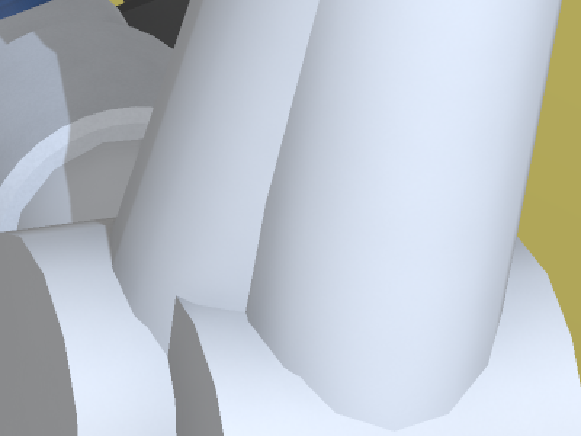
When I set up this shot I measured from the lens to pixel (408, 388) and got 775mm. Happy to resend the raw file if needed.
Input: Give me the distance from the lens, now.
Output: 775mm
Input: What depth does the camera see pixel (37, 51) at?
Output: 888mm
